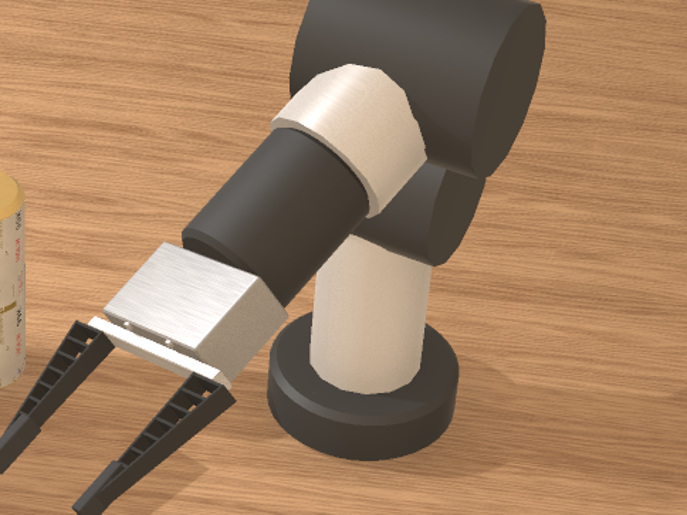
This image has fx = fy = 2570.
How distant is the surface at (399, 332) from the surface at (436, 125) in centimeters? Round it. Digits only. 32
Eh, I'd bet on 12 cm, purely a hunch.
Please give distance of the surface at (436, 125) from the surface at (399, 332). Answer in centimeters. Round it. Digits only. 32
